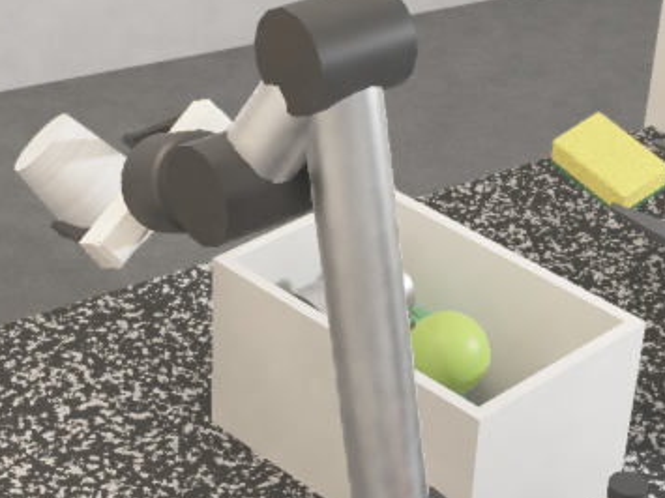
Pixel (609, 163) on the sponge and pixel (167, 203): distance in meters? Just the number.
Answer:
0.6
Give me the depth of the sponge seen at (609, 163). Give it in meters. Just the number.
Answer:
1.73
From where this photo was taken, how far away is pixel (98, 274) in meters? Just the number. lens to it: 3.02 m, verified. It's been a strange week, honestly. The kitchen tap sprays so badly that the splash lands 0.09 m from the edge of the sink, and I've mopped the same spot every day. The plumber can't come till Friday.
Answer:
3.02
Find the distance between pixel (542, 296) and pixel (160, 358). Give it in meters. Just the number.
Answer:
0.38
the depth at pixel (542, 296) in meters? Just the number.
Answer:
1.57
